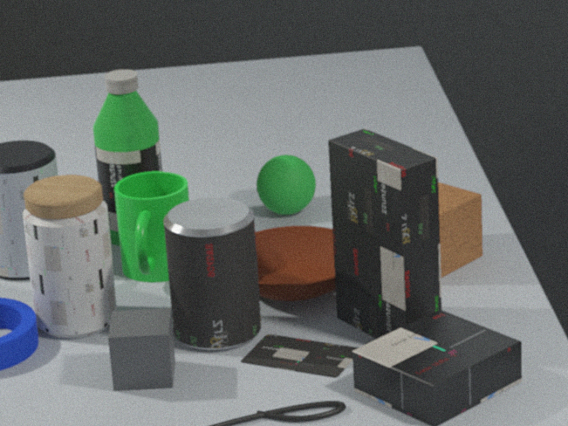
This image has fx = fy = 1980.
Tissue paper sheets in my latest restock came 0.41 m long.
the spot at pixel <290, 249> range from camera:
1.78 m
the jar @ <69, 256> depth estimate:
1.63 m
